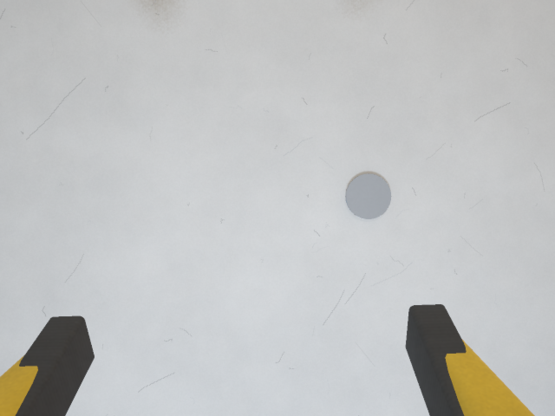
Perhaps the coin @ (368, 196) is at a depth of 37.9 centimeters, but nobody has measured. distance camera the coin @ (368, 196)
26 centimeters.

